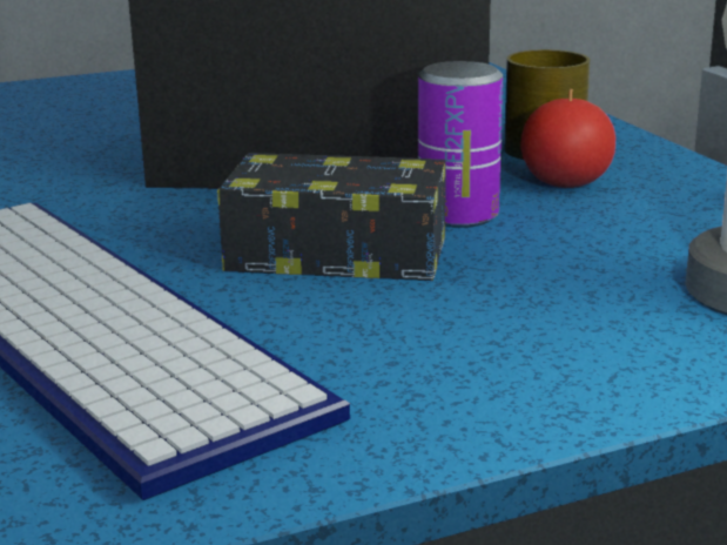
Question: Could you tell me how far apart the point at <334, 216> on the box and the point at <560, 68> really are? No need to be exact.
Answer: About 13 inches apart.

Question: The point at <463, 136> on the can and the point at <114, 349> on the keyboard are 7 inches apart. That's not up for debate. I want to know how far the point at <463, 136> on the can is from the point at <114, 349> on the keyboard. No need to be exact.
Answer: 7 inches

